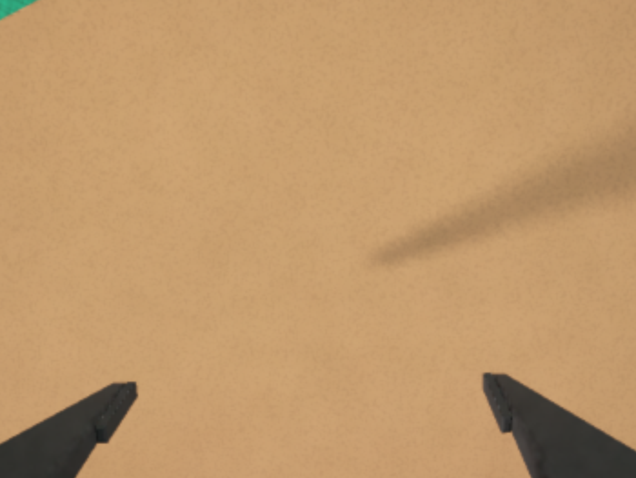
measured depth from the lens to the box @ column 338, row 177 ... 0.153m
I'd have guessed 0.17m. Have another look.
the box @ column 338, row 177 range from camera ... 0.153m
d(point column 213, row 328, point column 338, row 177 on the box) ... 0.059m
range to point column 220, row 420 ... 0.18m
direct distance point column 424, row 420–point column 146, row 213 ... 0.103m
